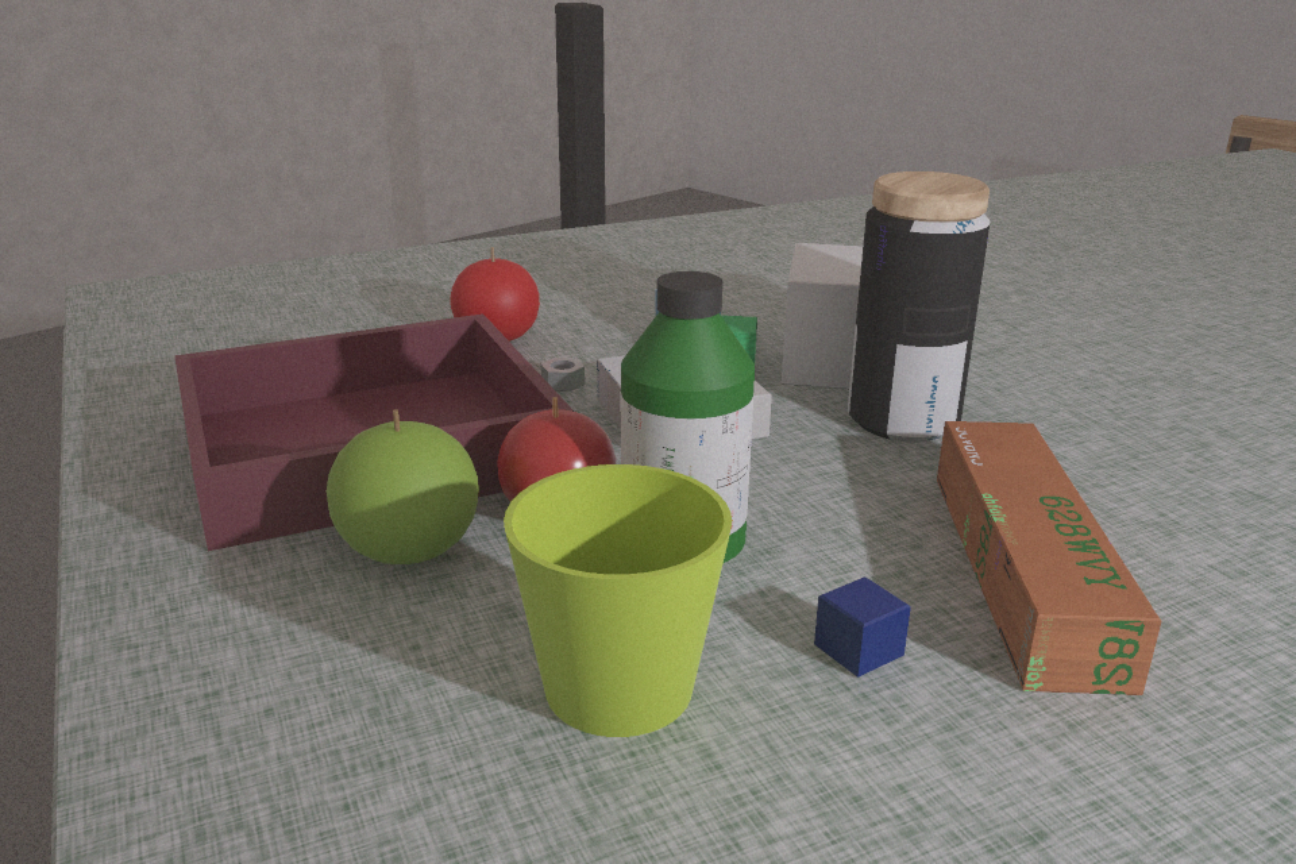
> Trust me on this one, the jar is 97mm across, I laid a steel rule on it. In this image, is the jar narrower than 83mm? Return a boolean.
false
